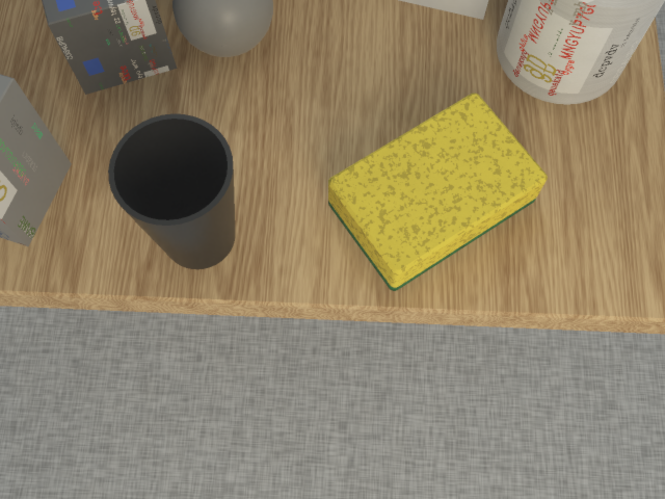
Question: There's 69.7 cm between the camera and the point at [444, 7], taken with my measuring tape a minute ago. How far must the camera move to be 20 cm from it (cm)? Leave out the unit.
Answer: 49.7

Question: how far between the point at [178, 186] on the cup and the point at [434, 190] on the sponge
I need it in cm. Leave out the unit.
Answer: 19.4

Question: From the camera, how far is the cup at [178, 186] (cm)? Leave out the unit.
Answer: 59.8

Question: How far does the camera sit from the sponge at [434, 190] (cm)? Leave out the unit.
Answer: 59

